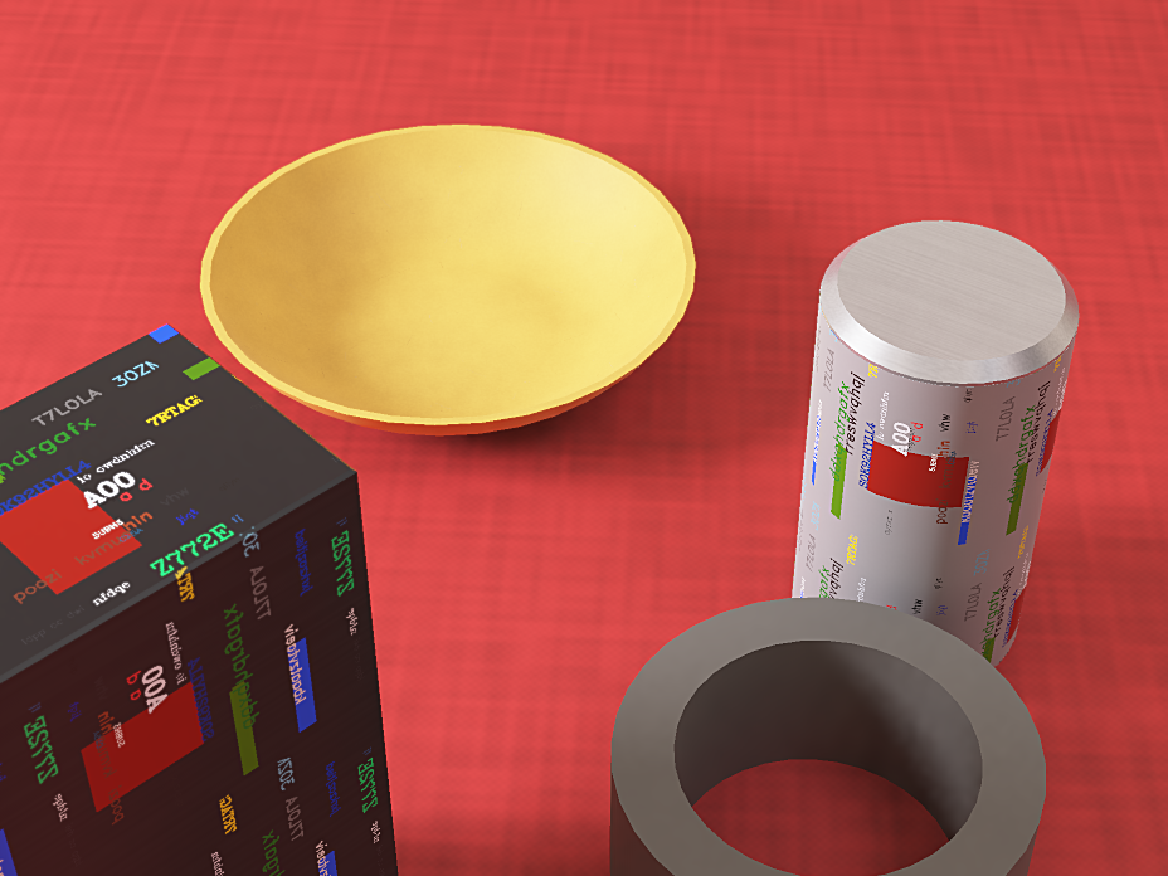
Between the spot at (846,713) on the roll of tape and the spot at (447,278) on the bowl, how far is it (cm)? 24.3 centimeters
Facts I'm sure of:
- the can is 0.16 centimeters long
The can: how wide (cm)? 6.4 centimeters
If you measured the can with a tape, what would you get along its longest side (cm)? I think there's been a mix-up: it looks like 10.5 centimeters, not 0.16 centimeters.
